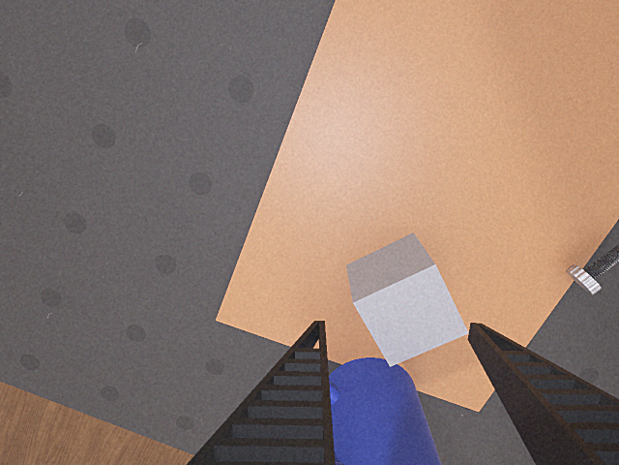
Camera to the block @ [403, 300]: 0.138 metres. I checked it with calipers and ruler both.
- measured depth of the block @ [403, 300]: 0.138 metres
